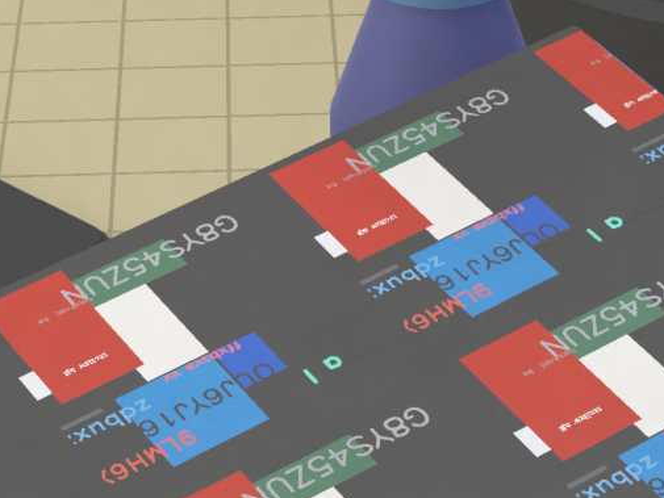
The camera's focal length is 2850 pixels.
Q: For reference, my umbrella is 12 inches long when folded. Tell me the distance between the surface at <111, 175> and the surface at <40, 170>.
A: ~0.8 inches.
